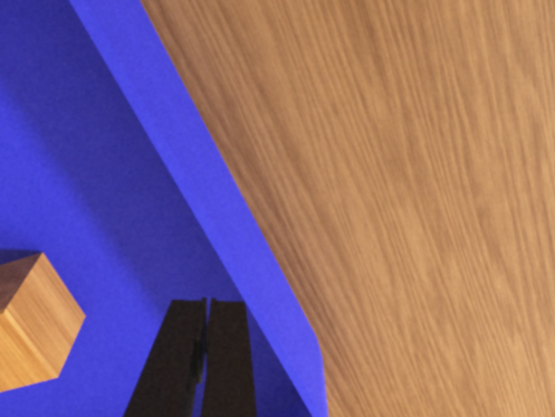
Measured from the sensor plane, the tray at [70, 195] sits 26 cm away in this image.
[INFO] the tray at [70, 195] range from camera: 26 cm
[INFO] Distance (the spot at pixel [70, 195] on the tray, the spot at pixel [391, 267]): 17 cm
